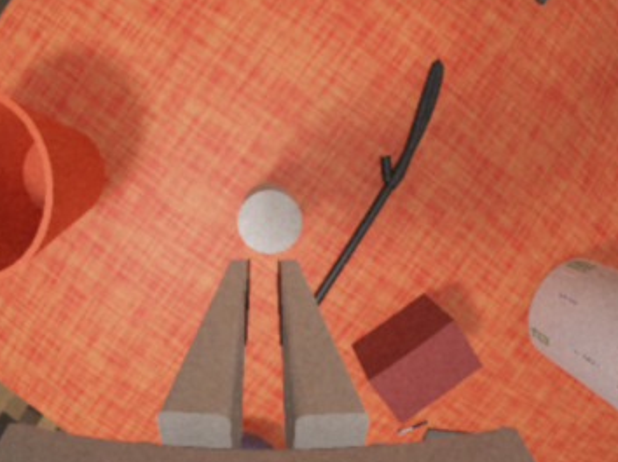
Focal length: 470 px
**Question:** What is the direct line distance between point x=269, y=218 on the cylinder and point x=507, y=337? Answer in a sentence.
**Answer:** That's roughly 7.7 inches.

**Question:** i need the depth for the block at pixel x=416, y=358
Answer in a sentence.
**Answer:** I'd estimate 9.5 inches.

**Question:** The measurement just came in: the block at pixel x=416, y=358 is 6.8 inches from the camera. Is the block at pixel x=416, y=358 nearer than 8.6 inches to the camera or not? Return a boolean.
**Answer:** true

